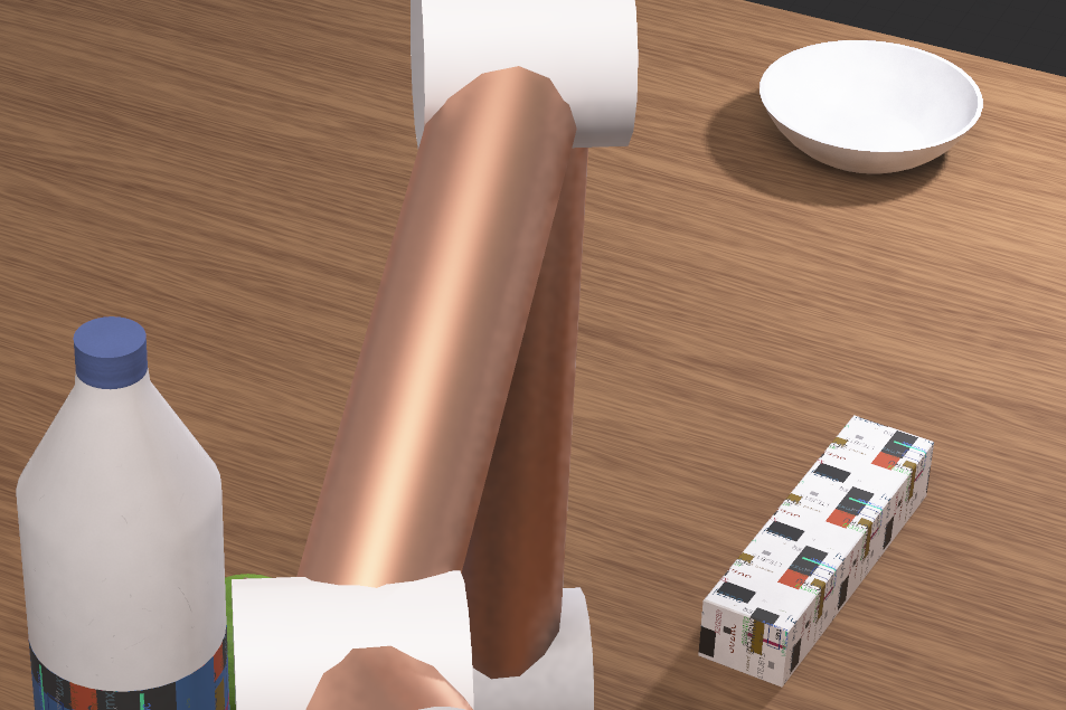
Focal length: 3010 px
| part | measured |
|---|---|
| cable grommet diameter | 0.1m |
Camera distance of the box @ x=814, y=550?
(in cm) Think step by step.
Physical size ≈ 5.8 cm
Edges: (772, 516), (860, 582)
Size in pixels = sqrt((860 - 772)^2 + (582 - 516)^2) = 110 px
Depth = focal length * physical size / size in pixels = 3010 * 5.8 / 110 = 158.7 cm
